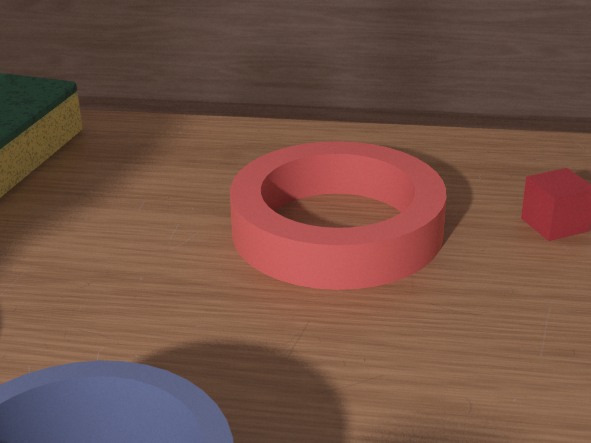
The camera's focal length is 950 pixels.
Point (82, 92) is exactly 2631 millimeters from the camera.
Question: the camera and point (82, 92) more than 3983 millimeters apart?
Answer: no

